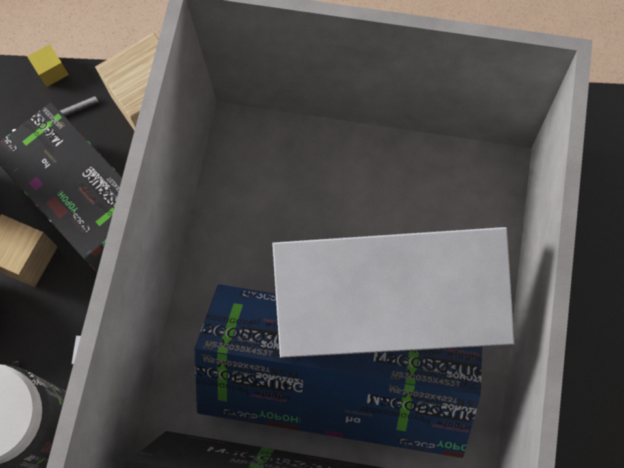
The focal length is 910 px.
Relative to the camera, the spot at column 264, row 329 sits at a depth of 66 centimeters.
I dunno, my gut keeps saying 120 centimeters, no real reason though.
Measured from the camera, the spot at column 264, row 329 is 66 centimeters away.
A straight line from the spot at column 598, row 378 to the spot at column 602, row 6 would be 136 centimeters long.
